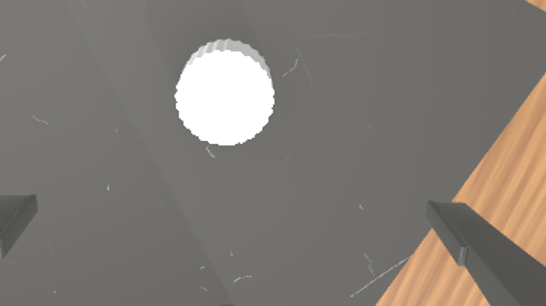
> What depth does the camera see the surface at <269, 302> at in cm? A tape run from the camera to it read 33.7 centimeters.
You said it's 33.7 centimeters.
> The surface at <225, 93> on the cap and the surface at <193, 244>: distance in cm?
Straight line: 10.4 centimeters.
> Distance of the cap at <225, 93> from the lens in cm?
That's 25.9 centimeters.
